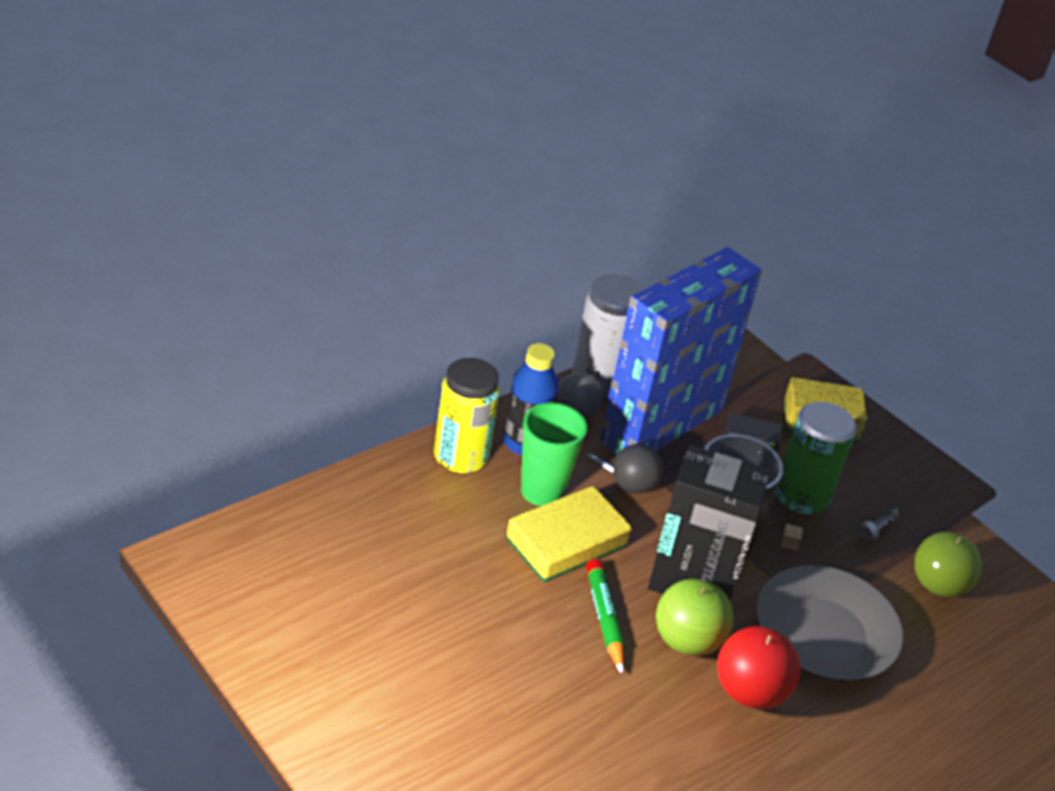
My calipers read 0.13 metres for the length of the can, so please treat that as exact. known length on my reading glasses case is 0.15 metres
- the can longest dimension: 0.13 metres
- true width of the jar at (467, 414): 0.06 metres
